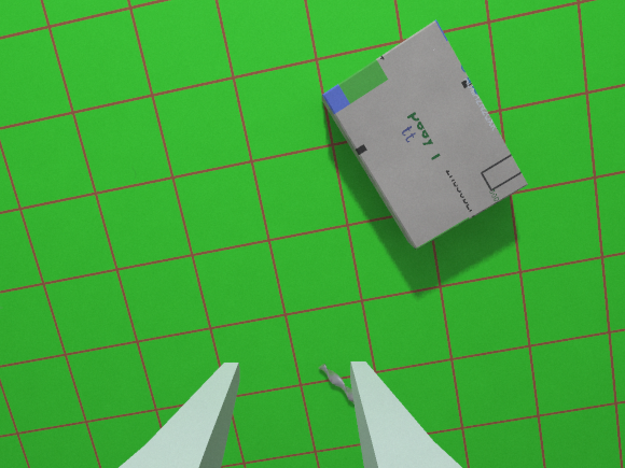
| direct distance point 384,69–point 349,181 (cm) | 5.9 |
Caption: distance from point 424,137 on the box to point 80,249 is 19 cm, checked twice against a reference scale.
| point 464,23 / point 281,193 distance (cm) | 12.4 |
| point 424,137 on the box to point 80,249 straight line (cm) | 19 |
